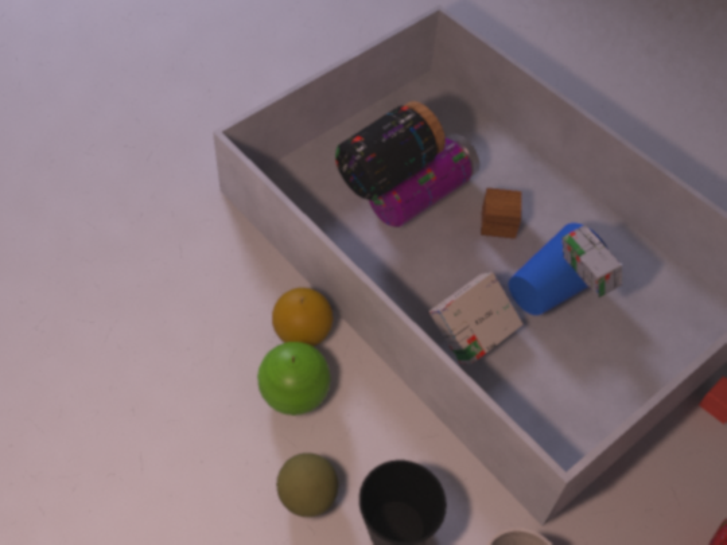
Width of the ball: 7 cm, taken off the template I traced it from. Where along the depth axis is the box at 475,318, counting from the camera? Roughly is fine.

120 cm.

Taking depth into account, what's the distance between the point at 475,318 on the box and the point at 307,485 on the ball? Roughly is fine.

32 cm.

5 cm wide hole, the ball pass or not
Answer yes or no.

No.

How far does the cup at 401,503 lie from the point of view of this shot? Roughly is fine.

110 cm.

